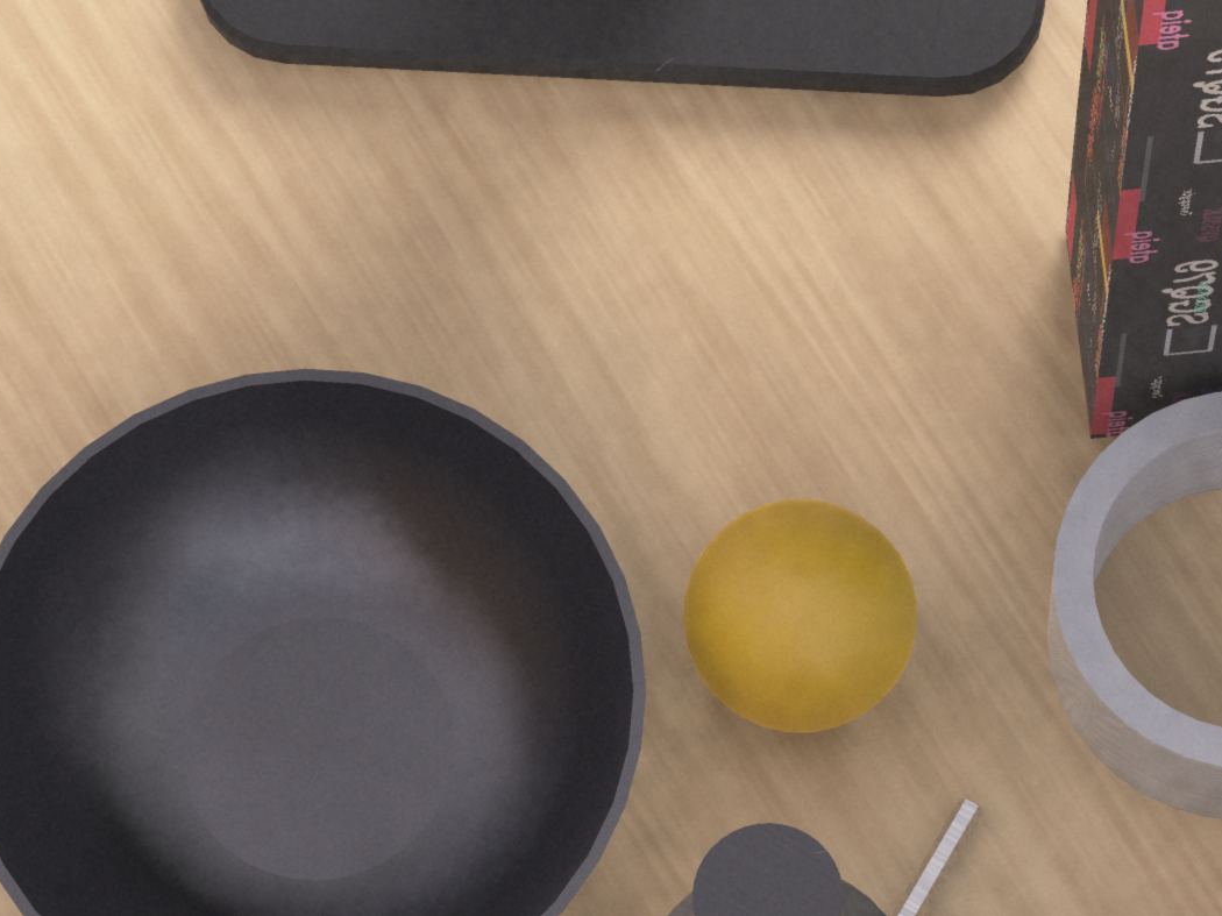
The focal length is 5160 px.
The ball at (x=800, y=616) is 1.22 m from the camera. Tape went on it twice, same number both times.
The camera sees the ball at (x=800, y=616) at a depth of 1.22 m.
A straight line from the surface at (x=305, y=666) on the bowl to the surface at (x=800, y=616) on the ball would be 0.13 m long.
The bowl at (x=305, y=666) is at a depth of 1.27 m.
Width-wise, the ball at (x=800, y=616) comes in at 0.06 m.
